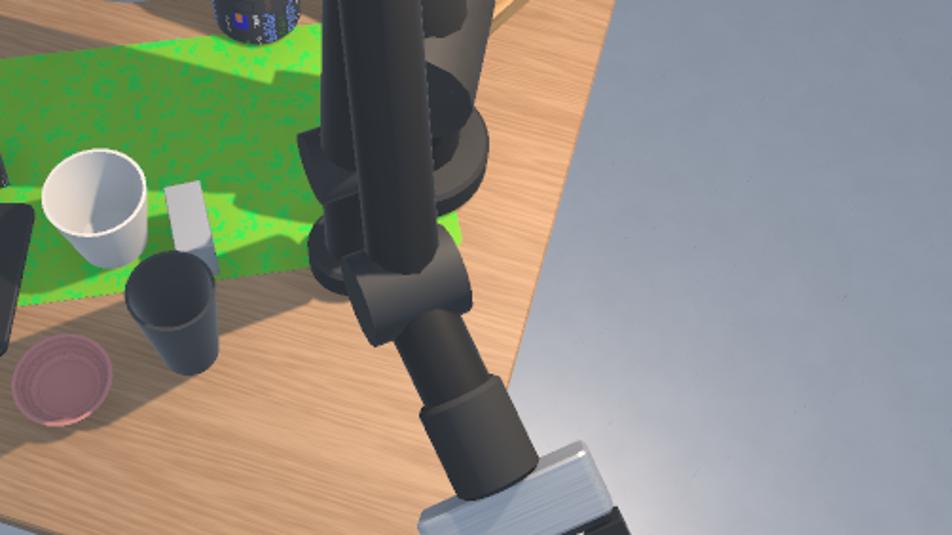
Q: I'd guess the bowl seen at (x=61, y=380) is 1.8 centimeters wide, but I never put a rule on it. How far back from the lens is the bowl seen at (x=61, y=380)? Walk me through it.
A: True size ~ 7.8 cm
Edge pixels: (12, 380), (110, 380)
Size in pixels = 110 - 12 = 98 px
Focal length ~ 1110 px
Depth = focal length * true size / size in pixels = 1110 * 7.8 / 98 = 88.3 cm
